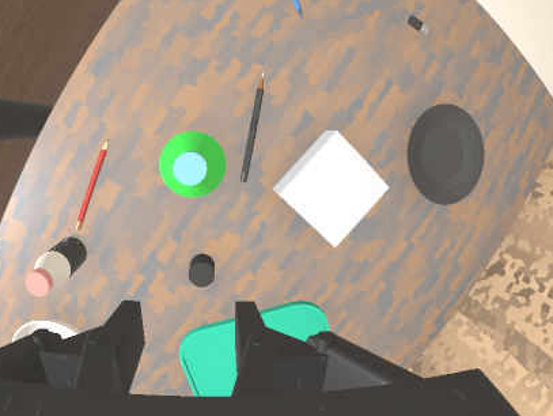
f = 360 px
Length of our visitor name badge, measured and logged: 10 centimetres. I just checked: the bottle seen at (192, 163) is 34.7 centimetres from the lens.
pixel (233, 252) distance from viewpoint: 54.8 centimetres.
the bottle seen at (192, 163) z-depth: 34.7 centimetres.
